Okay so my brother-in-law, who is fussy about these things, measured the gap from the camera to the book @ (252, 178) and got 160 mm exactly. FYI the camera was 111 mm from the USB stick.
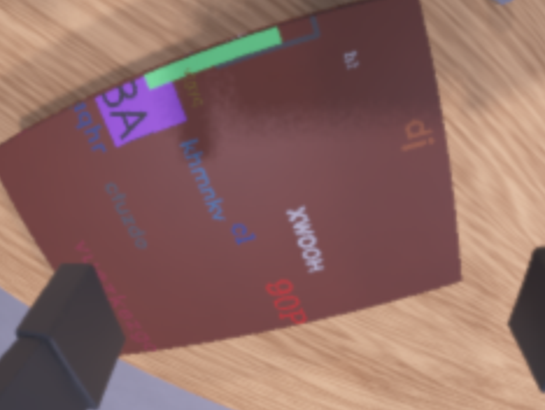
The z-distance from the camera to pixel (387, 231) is 169 mm.
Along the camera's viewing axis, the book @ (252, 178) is 160 mm out.
